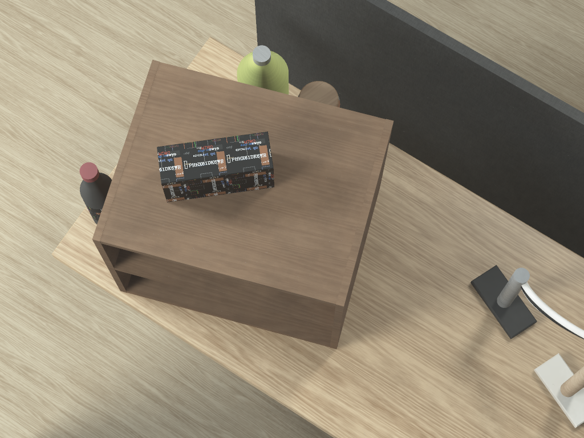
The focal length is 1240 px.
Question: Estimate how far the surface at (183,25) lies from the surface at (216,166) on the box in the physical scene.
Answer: Roughly 1.3 metres.

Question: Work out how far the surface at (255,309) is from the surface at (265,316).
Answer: Roughly 0.02 metres.

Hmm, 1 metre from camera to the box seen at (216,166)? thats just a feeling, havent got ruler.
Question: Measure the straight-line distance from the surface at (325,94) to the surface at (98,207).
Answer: Roughly 0.45 metres.

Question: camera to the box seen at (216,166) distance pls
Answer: Roughly 1.86 metres.

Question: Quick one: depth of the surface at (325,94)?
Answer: Roughly 2.22 metres.

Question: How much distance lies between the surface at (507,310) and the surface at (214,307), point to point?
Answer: Roughly 0.52 metres.

